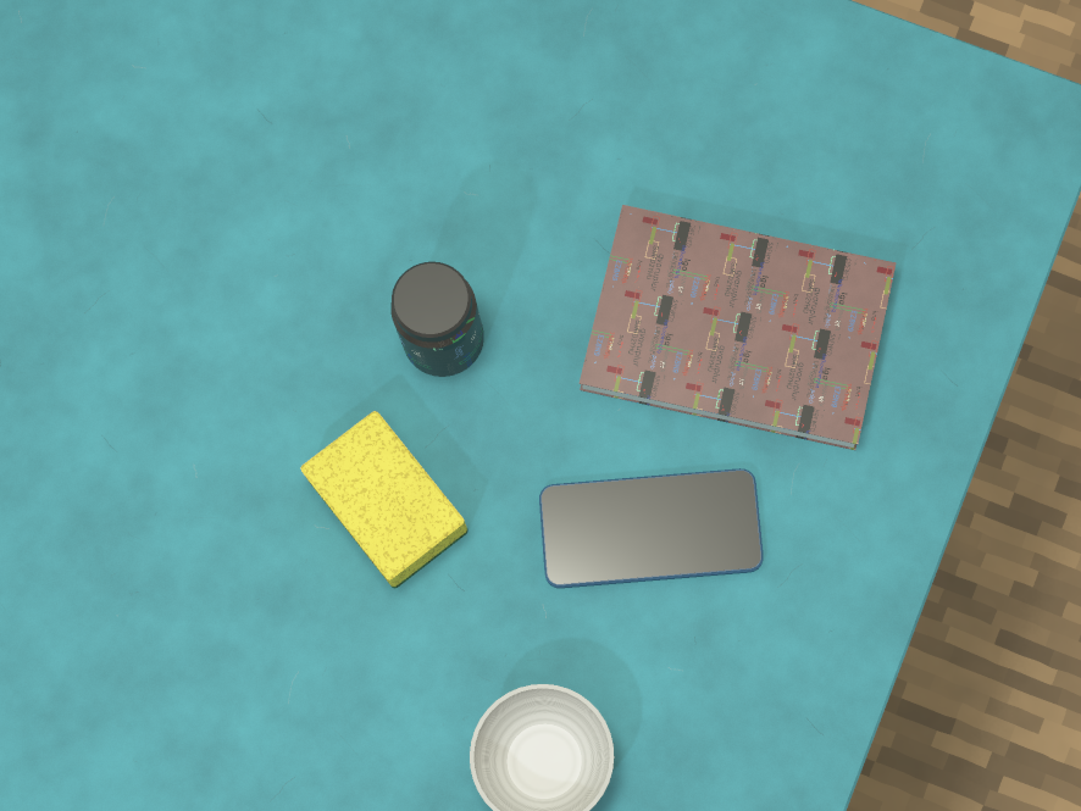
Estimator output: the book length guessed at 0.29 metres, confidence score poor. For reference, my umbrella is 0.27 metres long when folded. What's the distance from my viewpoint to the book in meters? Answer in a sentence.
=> Along the camera's viewing axis, the book is 1.58 metres out.
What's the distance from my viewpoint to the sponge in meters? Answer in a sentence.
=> The sponge is at a depth of 1.54 metres.
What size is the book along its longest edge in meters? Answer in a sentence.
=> The longest visible dimension of the book is 0.21 metres.
